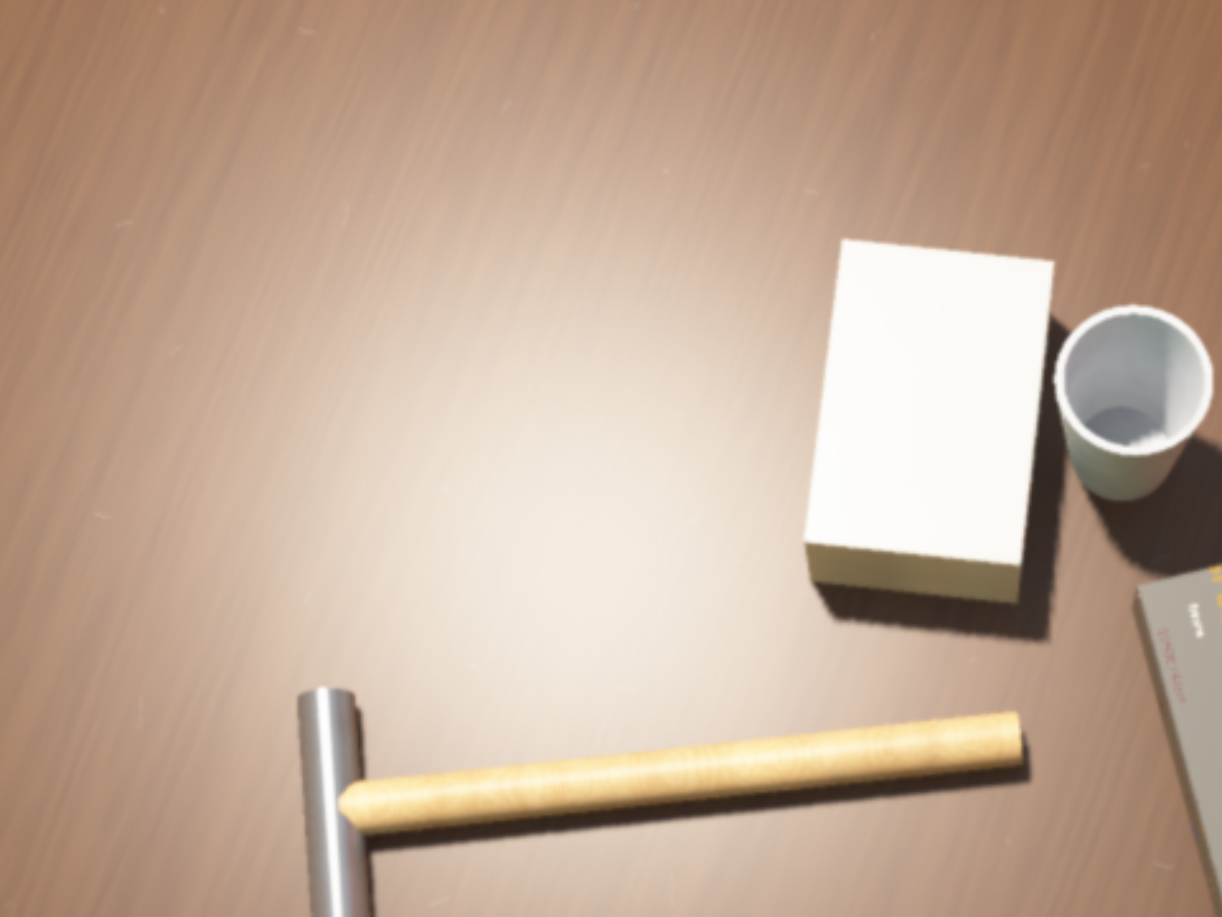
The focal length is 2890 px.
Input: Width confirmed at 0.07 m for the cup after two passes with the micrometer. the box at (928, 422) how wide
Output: 0.1 m wide.
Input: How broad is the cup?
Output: No need to estimate: it's 0.07 m.
